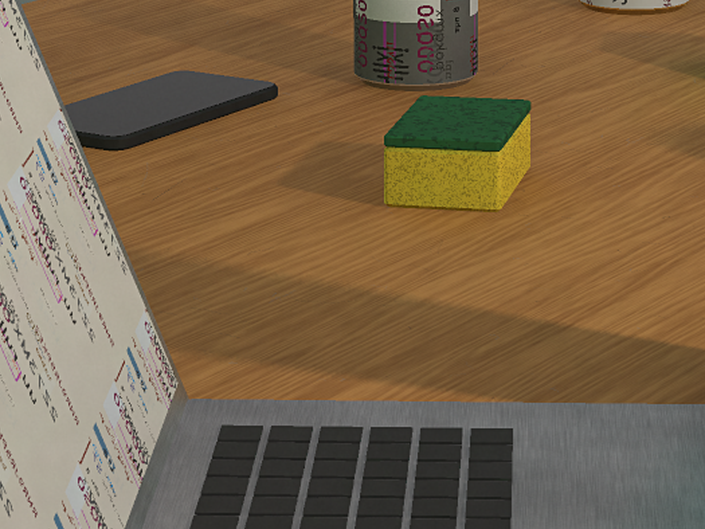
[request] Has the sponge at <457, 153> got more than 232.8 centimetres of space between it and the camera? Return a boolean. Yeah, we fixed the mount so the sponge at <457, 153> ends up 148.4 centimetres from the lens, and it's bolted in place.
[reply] False.
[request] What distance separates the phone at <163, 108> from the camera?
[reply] 168.6 centimetres.
